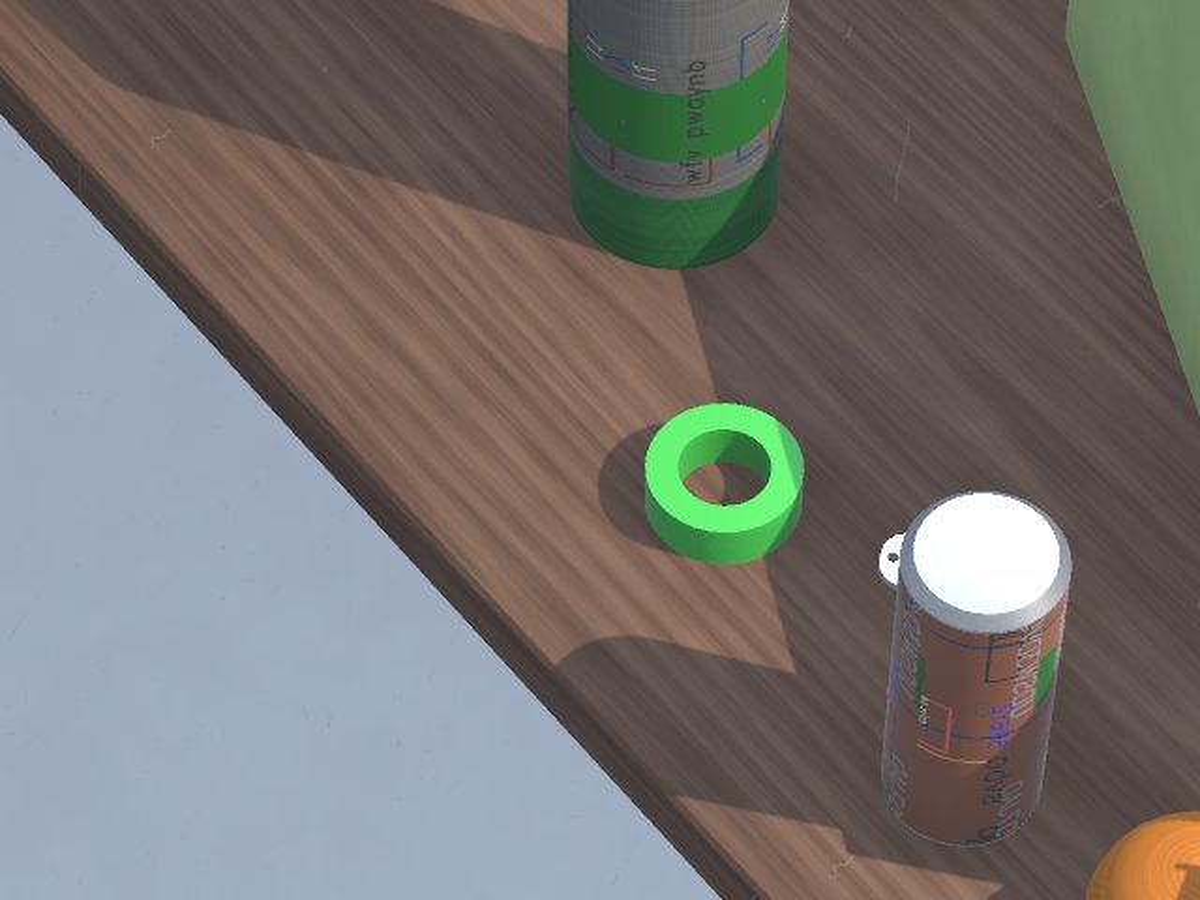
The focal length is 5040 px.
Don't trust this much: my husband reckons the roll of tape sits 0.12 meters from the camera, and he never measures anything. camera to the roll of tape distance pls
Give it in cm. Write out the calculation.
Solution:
True size ~ 5.3 cm
Endpoints: (645, 483), (801, 483)
Size in pixels = 801 - 645 = 156 px
Distance = focal length * true size / size in pixels = 5040 * 5.3 / 156 = 171.2 cm
